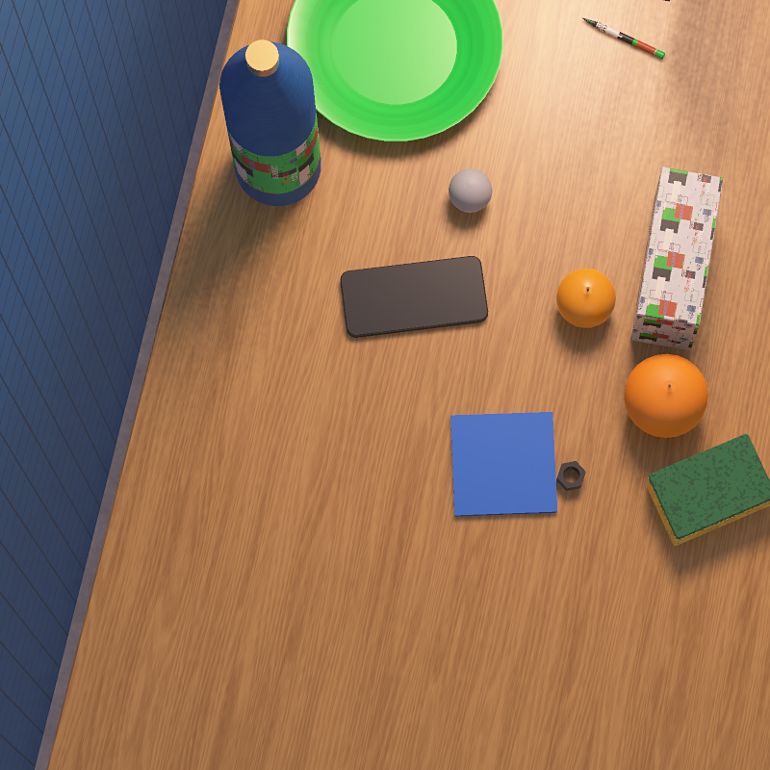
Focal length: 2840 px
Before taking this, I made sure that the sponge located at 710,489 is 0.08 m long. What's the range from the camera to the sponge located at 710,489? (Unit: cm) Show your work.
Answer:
True span = 8.0 cm (from the question)
Edge pixels: (658, 511), (763, 467)
Apparent span = √((763 - 658)² + (511 - 467)²) = 114 px
Depth = focal length · true span / apparent span = 2840 · 8.0 / 114 = 199.3 cm
